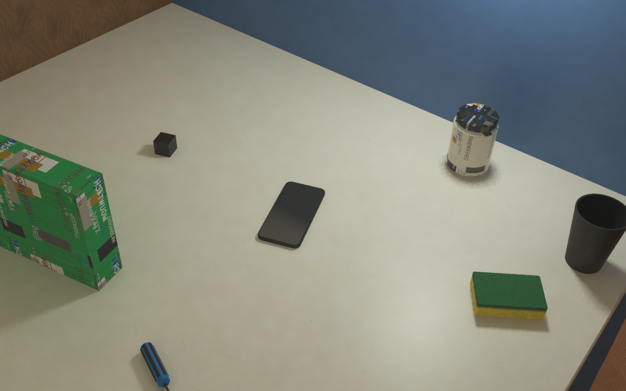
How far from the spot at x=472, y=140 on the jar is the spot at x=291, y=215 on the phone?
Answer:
Approximately 34 centimetres
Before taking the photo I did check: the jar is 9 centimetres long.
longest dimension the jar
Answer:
9 centimetres
